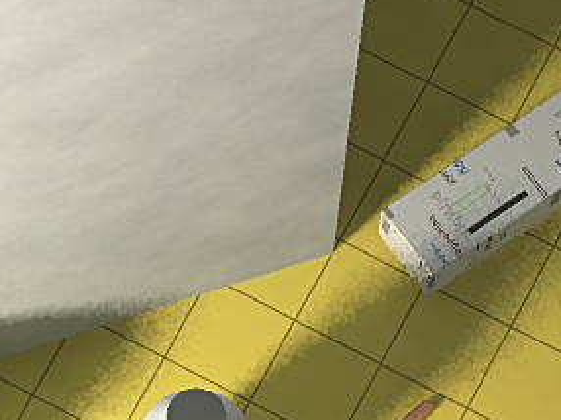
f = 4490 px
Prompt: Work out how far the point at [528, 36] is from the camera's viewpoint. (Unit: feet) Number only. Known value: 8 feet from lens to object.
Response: 8

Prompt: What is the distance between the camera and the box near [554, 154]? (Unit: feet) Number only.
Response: 7.8

